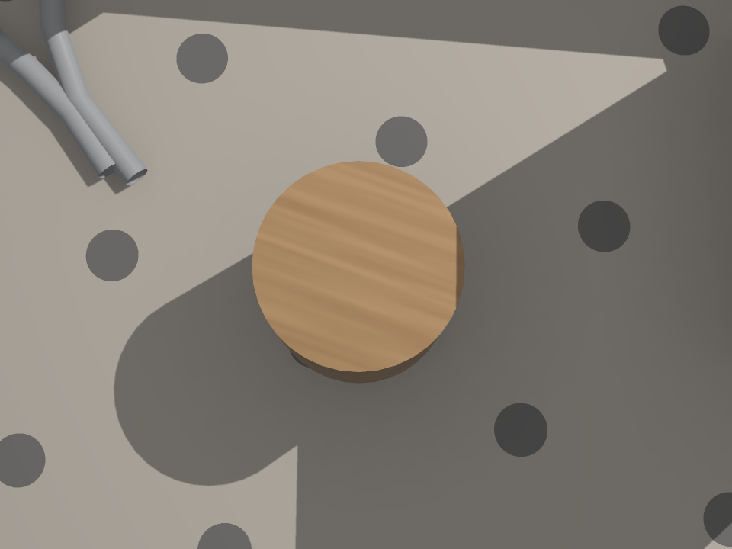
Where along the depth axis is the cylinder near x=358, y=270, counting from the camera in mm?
276mm.
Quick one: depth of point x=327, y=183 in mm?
279mm.
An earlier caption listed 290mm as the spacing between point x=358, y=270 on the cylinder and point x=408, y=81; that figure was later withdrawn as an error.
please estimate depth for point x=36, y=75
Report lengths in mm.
330mm.
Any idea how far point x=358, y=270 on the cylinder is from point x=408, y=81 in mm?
79mm.
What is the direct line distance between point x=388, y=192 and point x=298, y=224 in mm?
21mm.
